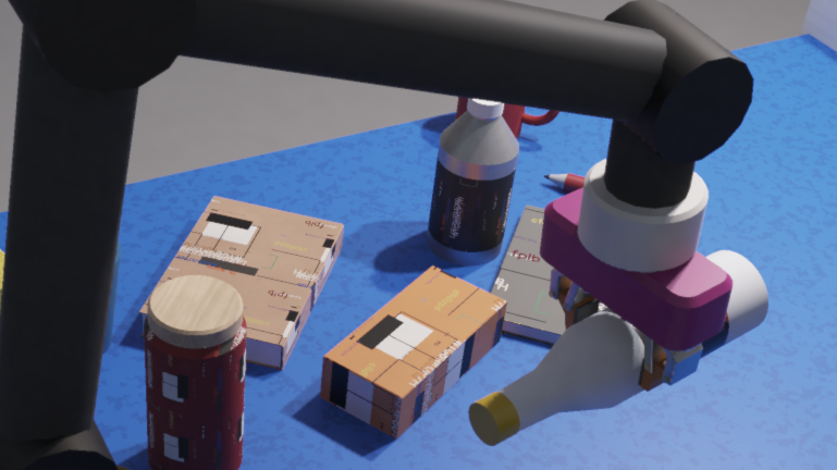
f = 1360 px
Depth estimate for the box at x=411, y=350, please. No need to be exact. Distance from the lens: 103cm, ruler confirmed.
103cm
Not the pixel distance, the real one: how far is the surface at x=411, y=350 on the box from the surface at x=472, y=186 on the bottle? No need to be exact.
About 18cm
